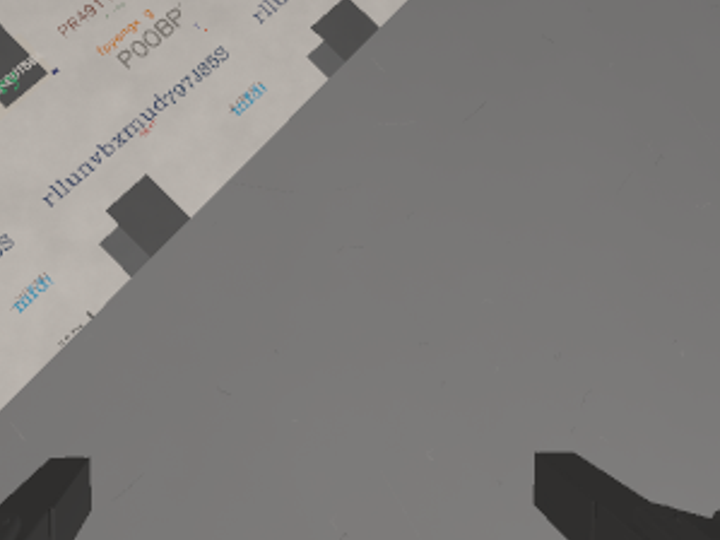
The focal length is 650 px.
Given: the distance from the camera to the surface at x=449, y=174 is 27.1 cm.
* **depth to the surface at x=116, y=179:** 84.5 cm
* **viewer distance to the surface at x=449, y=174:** 27.1 cm
